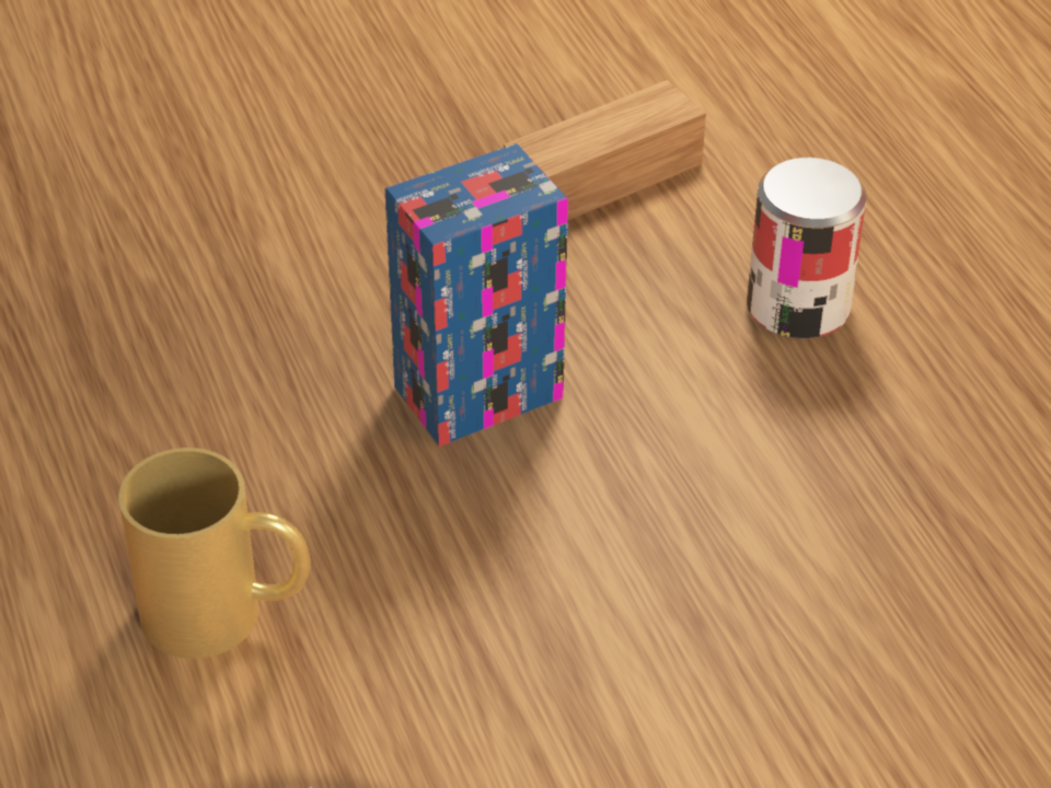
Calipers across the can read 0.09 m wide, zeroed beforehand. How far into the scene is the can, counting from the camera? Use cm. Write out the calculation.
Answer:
Physical size = 9.0 cm, as given
Opposite edges: (752, 243), (857, 254)
Size in pixels = sqrt((857 - 752)^2 + (254 - 243)^2) = 106 px
Focal length ≈ 2210 px
Depth = focal length * physical size / size in pixels = 2210 * 9.0 / 106 = 187.6 cm
